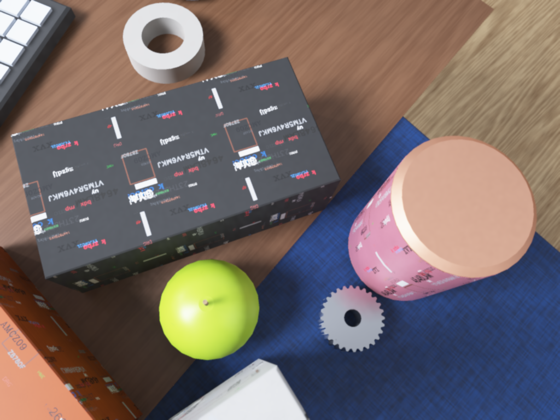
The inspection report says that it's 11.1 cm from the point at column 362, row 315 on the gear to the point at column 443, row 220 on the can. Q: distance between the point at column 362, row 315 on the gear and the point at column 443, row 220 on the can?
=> 11.1 cm.
